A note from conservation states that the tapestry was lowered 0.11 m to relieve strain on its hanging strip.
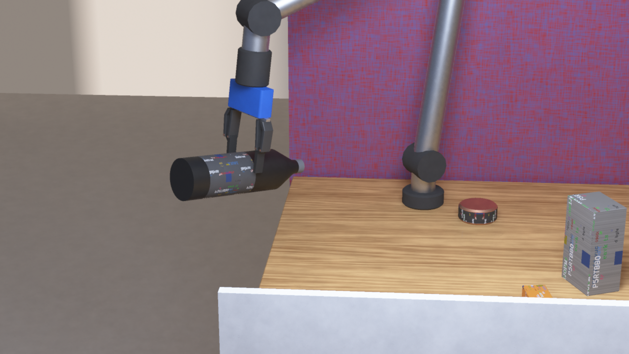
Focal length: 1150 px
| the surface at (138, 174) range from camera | 5.6 m |
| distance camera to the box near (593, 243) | 2.12 m |
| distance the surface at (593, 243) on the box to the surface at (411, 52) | 0.76 m |
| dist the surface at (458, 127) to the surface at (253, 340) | 1.1 m |
